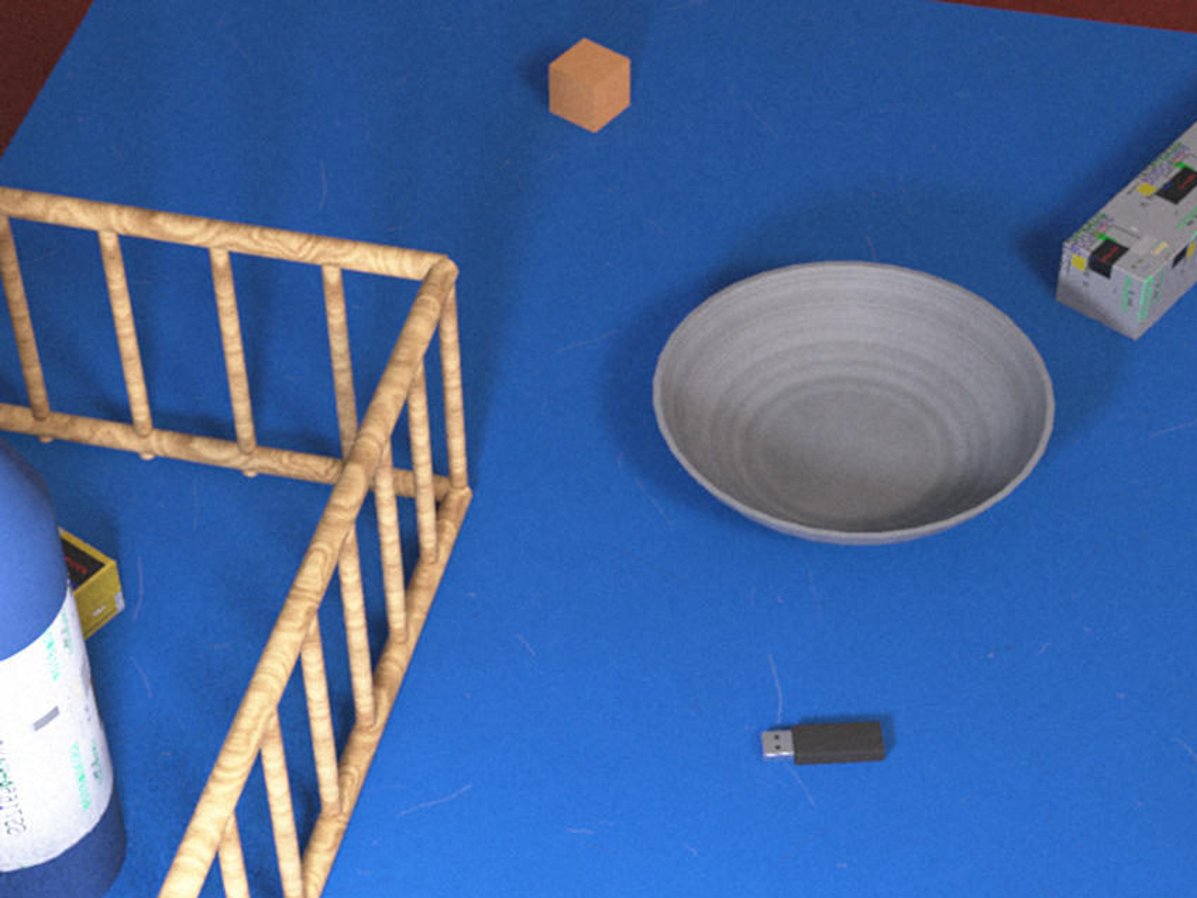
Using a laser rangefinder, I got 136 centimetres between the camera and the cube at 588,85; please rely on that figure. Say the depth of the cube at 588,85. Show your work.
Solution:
Depth ≈ 136.0 cm (as stated)
So the depth is 136.0 cm.
